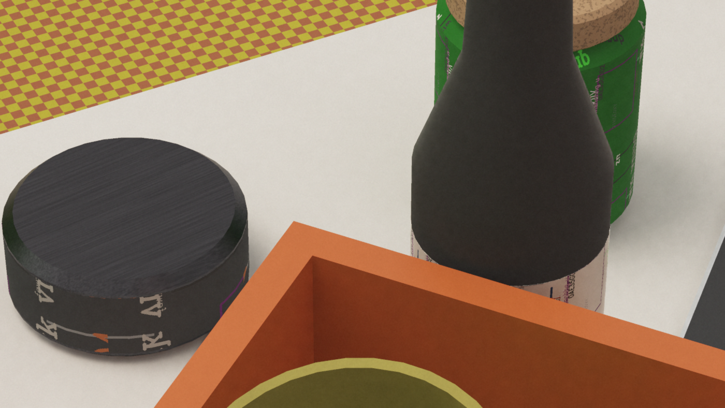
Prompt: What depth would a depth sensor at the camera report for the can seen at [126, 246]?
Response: About 99.3 cm

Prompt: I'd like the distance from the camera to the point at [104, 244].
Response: About 99.4 cm

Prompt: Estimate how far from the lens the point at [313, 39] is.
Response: About 242.4 cm

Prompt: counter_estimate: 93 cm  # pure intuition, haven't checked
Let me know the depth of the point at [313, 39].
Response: About 242.4 cm

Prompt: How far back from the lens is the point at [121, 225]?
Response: About 100.1 cm

